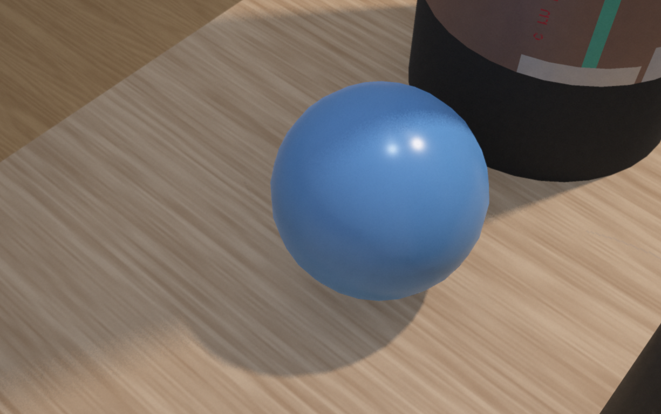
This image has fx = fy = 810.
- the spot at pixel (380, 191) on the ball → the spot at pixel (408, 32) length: 12.4 centimetres
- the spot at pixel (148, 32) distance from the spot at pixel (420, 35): 123.8 centimetres
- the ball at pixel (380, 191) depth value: 18.1 centimetres
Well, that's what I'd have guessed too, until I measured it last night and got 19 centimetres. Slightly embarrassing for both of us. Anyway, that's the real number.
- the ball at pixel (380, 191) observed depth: 19 centimetres
